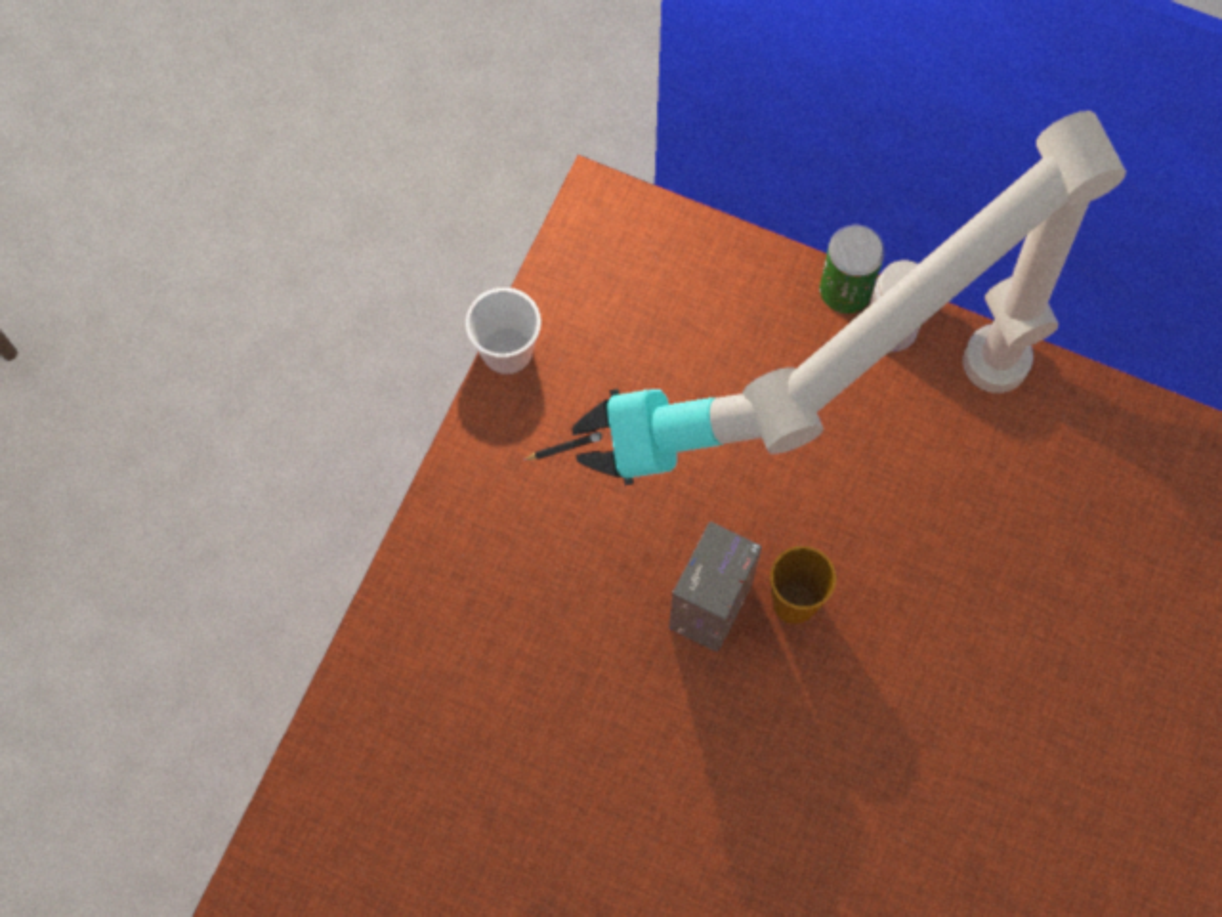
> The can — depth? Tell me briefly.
Maybe 2.22 meters.
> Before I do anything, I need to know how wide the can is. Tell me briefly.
Around 0.06 meters, I'd say.
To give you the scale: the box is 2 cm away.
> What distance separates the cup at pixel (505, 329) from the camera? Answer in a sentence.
The cup at pixel (505, 329) sits about 2.32 meters away.
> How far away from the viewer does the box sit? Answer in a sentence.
It looks closer to 2.05 meters, so I'd double-check that 2 cm.
